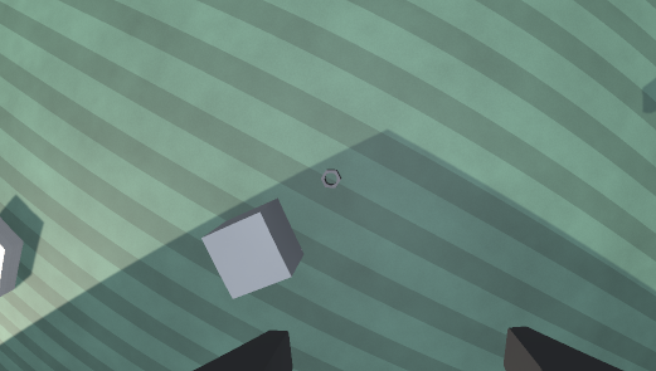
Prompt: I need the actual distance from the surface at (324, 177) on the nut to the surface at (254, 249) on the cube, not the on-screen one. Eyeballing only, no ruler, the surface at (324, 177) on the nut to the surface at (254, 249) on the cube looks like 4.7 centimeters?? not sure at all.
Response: About 5.5 centimeters, straight-line.

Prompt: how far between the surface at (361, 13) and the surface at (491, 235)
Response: Straight line: 14.7 centimeters.

